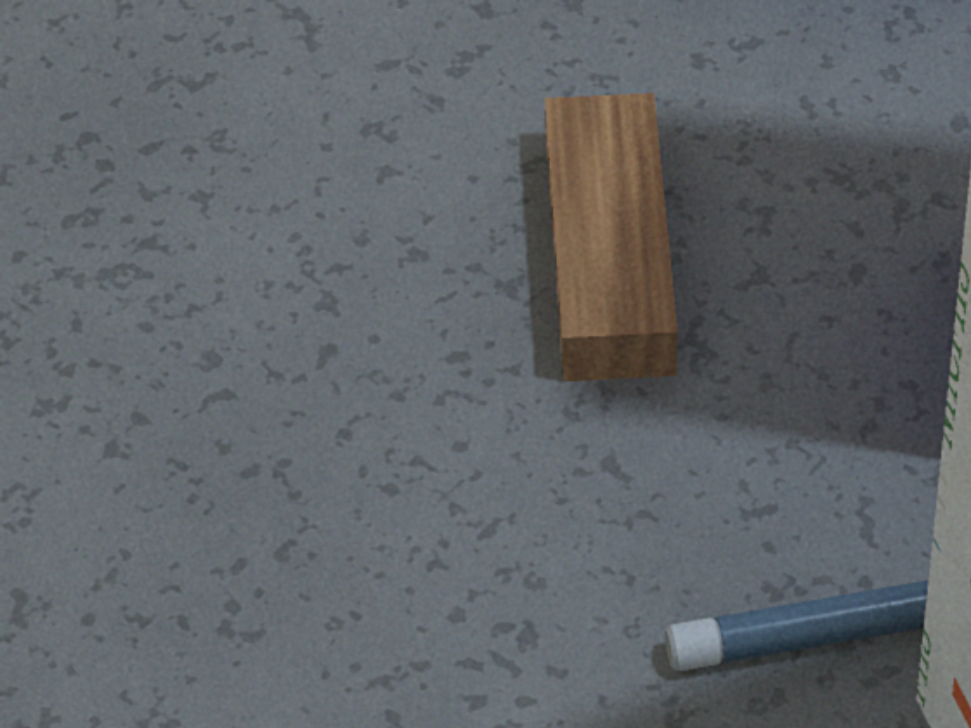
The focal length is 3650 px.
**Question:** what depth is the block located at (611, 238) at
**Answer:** 844 millimeters

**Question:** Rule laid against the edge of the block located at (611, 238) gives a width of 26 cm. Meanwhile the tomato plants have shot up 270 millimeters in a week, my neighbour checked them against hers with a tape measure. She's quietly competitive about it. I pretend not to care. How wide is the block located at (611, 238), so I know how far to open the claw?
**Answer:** About 26 millimeters, going by the photo. Is 26 cm a typo?

